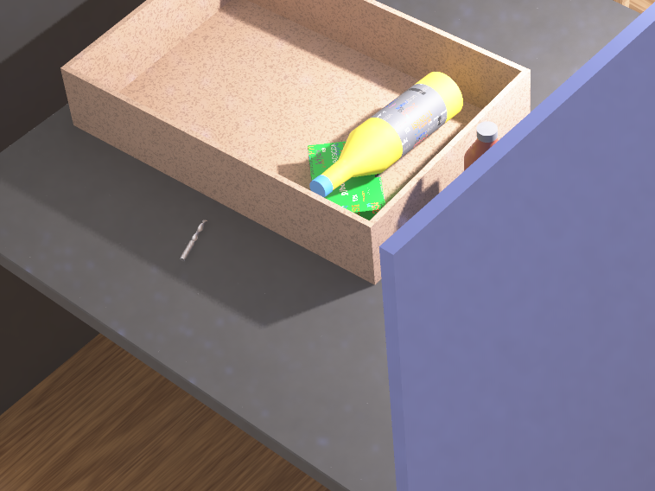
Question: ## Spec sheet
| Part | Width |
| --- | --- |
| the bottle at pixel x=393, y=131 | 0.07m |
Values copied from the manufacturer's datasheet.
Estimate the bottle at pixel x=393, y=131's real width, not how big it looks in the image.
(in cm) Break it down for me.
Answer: Actual size = 7.0 cm (your figure)
There's nothing to calculate: the width is 7.0 cm.
